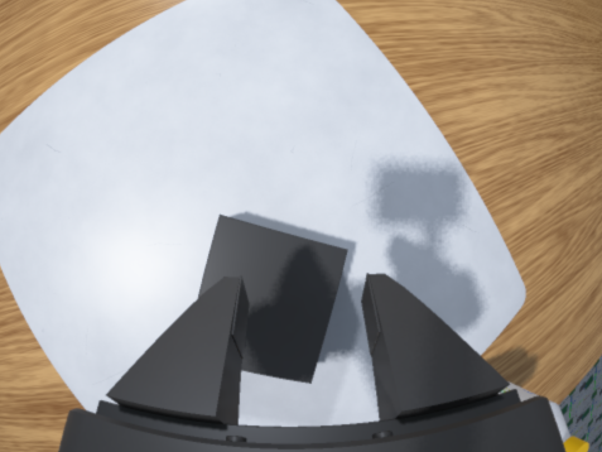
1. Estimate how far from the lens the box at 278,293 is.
Looks like 17.7 centimetres.
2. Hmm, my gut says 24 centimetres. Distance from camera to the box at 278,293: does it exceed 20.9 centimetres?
no
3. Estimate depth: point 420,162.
22.9 centimetres or so.
